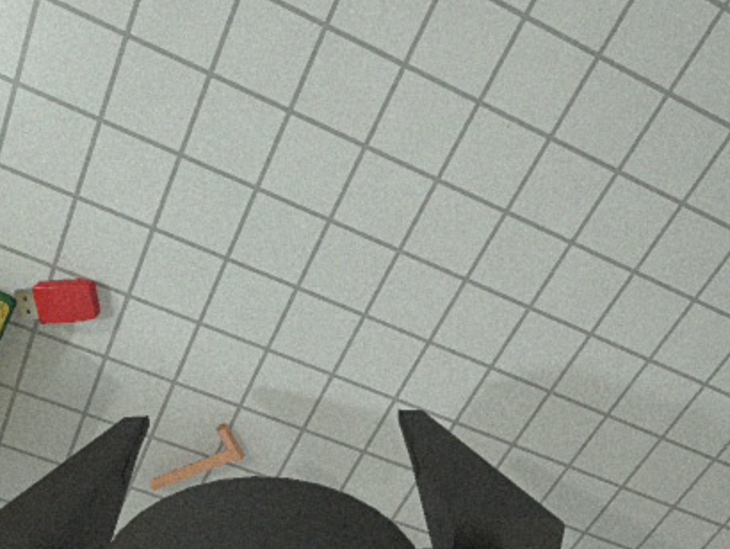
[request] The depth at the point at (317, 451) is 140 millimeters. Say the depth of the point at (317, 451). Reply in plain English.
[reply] The depth of the point at (317, 451) is 140 millimeters.
